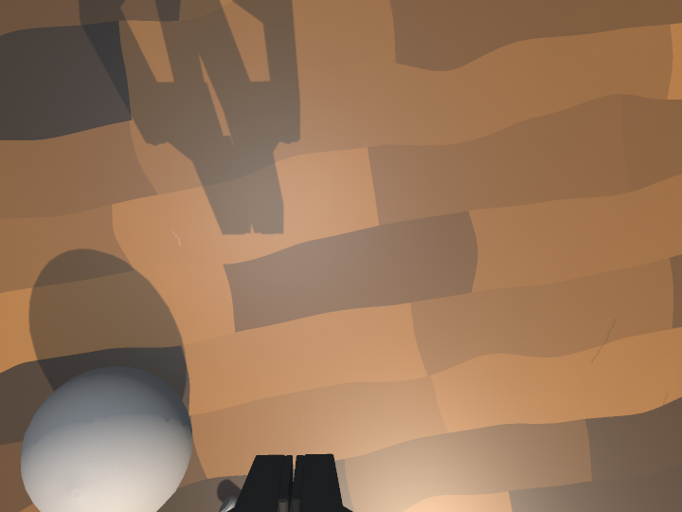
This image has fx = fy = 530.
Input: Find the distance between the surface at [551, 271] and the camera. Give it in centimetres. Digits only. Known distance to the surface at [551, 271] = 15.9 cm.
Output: 15.9
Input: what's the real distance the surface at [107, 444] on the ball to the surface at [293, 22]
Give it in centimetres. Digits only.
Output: 11.6
